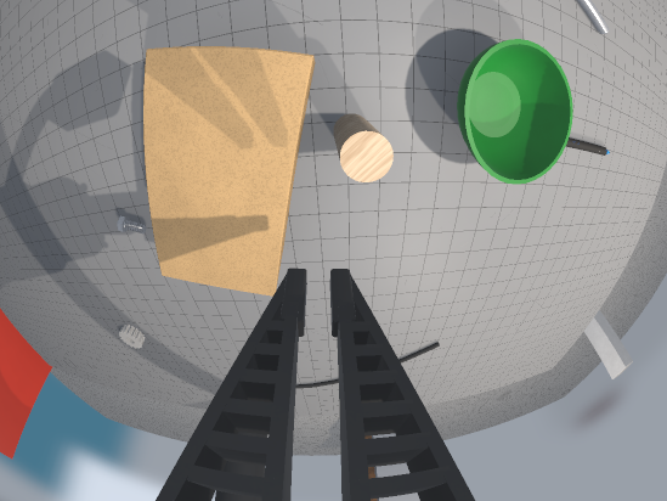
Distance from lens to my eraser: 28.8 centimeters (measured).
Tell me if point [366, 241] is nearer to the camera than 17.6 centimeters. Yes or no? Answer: No.
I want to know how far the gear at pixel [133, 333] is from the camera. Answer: 26.7 centimeters.
